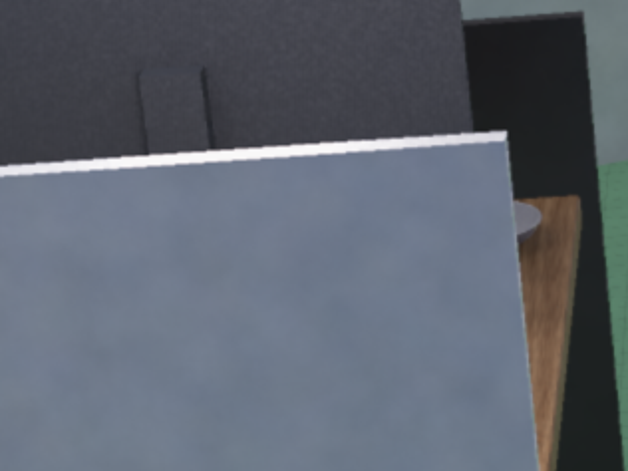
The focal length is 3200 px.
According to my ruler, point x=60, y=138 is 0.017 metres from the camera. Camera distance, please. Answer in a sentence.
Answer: Roughly 2.87 metres. The 0.017 metres figure must have the wrong number or unit.
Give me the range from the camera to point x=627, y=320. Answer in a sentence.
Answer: The depth is 5.07 metres.
